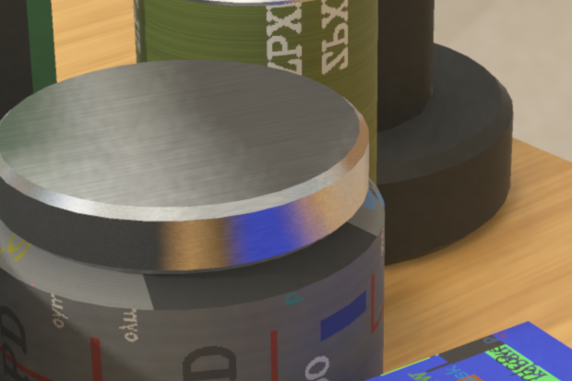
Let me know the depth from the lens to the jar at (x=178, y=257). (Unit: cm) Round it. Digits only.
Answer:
37
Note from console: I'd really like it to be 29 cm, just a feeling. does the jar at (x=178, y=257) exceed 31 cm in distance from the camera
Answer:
Yes.
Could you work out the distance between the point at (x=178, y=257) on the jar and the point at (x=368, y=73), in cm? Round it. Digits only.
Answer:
14
